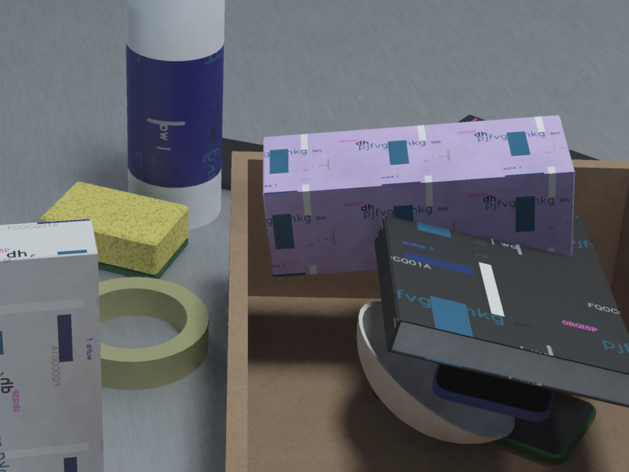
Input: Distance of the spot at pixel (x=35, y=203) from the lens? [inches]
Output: ~50.6 inches
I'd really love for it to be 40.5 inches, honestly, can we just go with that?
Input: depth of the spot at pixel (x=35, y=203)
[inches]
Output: ~50.6 inches
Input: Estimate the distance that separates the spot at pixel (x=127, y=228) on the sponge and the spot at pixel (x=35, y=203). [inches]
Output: ~5.1 inches
